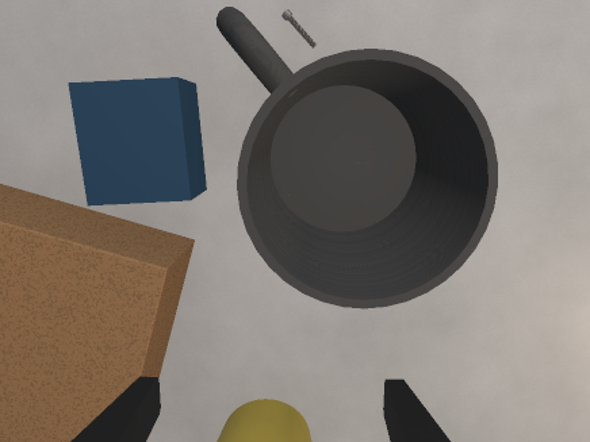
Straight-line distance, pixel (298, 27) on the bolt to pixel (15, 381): 8 inches.
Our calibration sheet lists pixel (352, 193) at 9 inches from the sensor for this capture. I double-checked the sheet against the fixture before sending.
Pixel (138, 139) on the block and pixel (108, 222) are 2 inches apart.
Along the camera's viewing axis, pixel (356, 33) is 9 inches out.
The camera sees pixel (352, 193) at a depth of 9 inches.
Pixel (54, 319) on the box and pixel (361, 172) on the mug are 6 inches apart.
